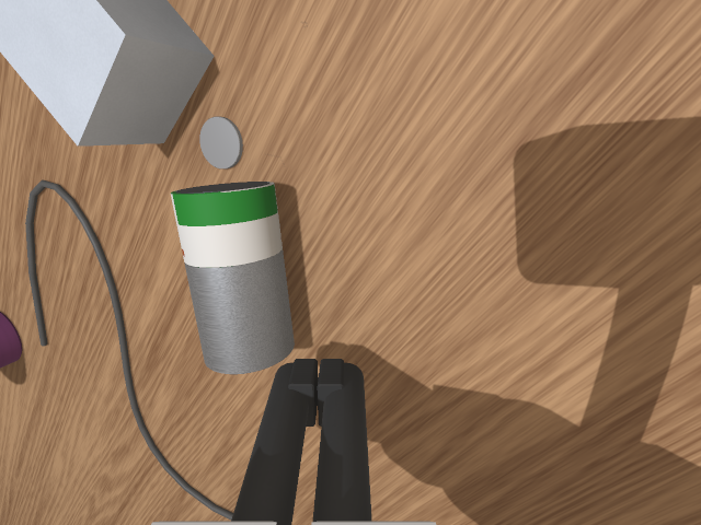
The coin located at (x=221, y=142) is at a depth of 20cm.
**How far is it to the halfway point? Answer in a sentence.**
That would be 10cm.

